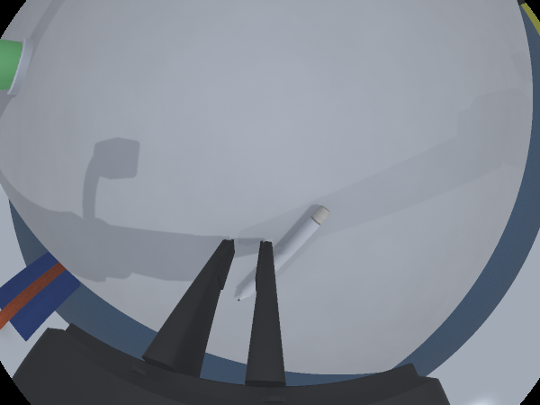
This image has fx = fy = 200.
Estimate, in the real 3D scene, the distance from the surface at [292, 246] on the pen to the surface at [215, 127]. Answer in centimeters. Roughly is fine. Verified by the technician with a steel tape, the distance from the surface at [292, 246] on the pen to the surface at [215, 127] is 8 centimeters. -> 8 centimeters
